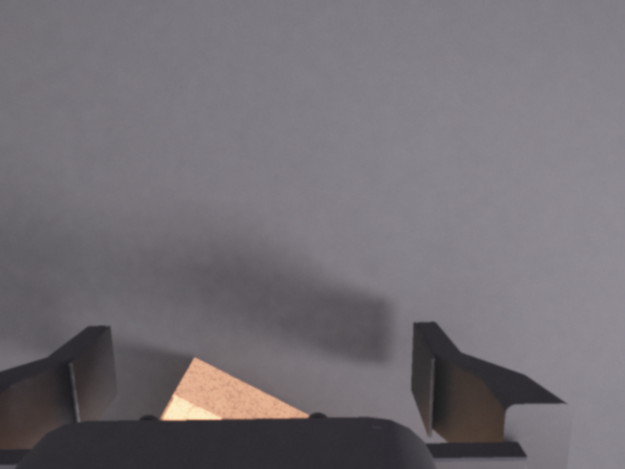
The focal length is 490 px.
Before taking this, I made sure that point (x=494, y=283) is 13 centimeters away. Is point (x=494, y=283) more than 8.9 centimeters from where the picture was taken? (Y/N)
Y

